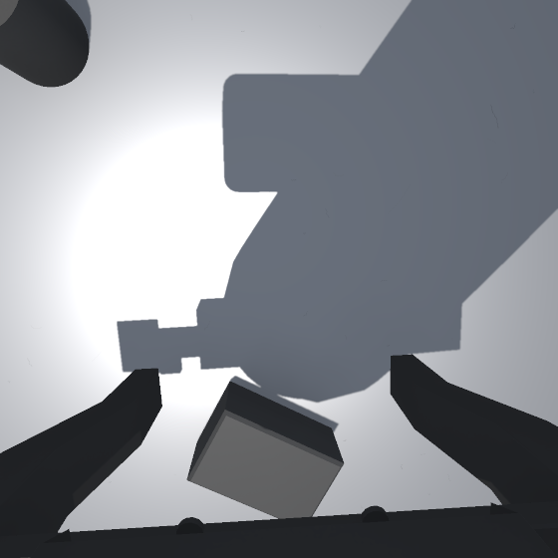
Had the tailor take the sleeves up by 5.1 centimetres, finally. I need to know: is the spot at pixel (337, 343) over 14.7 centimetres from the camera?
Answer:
Yes
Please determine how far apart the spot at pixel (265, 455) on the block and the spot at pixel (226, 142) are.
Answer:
Somewhere around 13.4 centimetres.
